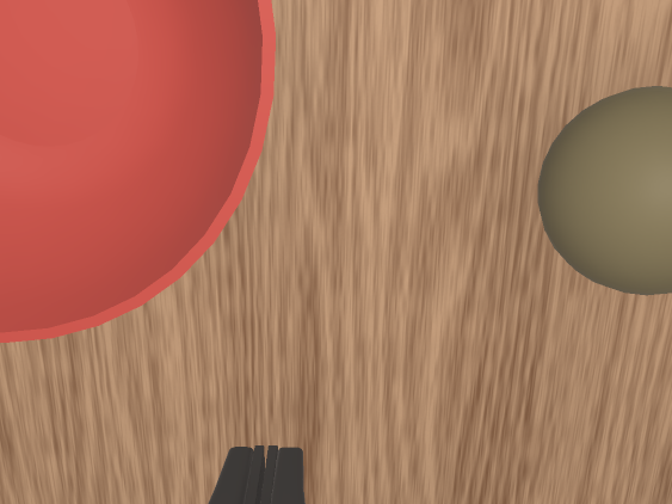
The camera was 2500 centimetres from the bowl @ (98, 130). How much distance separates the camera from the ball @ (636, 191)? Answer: 14.5 centimetres, roughly.
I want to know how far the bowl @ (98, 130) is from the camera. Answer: It looks closer to 18.8 centimetres, so I'd double-check that 2500 centimetres.
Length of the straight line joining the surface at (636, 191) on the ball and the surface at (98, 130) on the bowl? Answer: About 15.2 centimetres apart.
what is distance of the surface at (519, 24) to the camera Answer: Its depth is about 18.2 centimetres.
